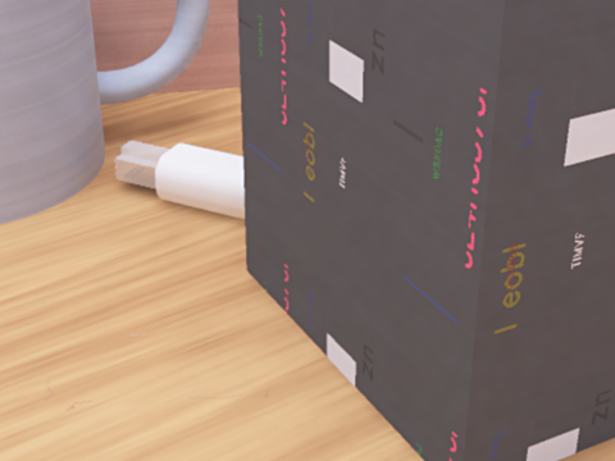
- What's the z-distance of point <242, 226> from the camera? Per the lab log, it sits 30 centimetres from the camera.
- 30 centimetres
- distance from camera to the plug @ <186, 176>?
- approx. 30.2 centimetres
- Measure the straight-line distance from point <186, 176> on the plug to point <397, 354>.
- approx. 10.8 centimetres
